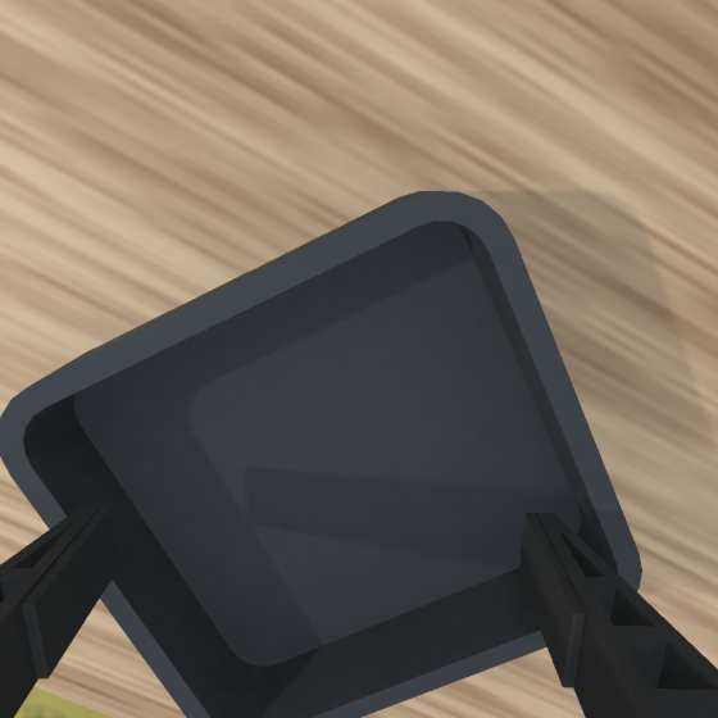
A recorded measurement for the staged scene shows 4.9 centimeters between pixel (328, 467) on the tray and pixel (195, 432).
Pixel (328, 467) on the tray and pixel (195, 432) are 4.9 centimeters apart.
